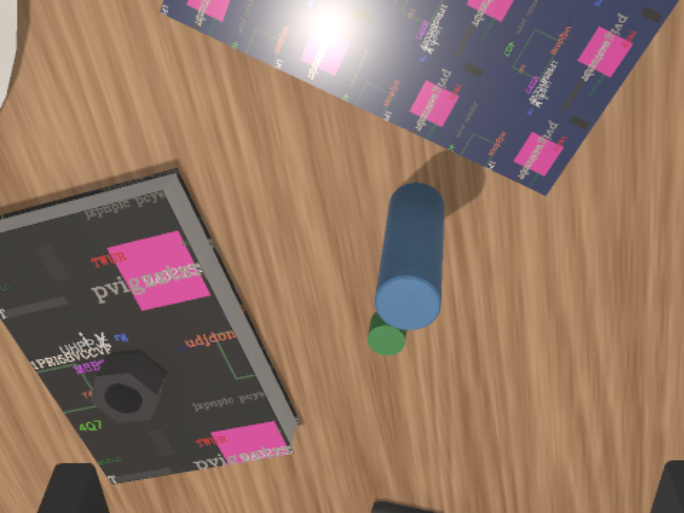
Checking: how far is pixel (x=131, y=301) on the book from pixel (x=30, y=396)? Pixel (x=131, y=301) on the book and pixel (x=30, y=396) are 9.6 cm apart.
9.6 cm
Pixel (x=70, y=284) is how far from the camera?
about 31.4 cm
